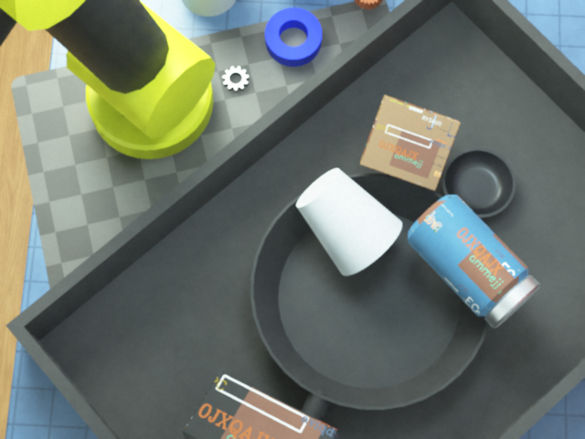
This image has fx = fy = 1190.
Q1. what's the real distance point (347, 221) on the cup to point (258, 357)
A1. 170 mm

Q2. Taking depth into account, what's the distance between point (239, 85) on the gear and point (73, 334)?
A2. 317 mm

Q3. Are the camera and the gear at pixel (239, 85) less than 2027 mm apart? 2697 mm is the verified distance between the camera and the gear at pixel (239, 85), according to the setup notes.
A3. no

